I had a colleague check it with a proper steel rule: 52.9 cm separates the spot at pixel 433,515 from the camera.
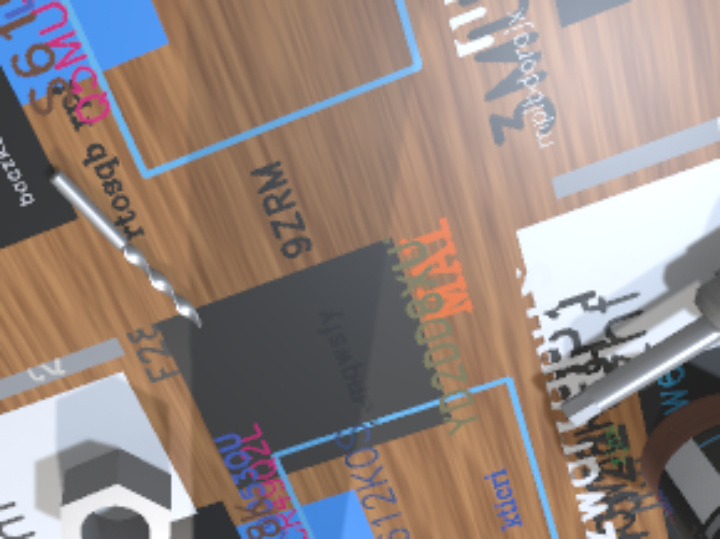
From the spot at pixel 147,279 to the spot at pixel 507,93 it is 16.9 cm.
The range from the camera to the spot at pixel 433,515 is 52.9 cm.
